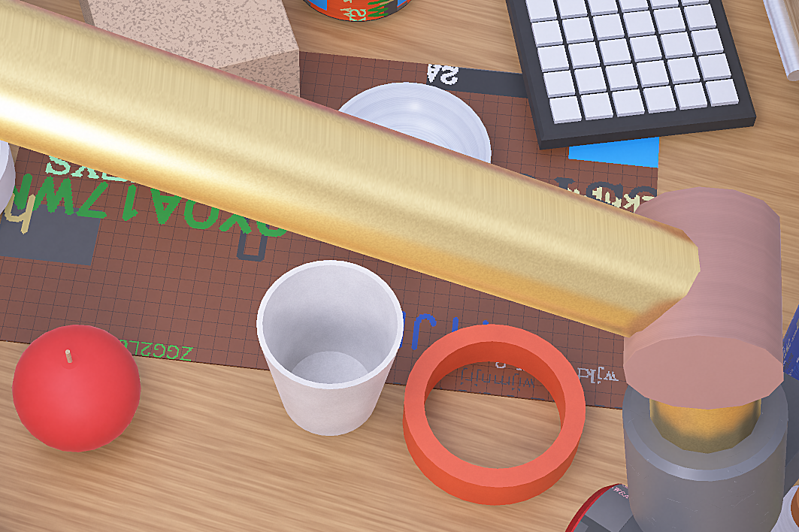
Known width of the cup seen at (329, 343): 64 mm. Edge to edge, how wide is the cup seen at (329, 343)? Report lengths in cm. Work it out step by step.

Real size ≈ 6.4 cm, as given
Answer: 6.4 cm
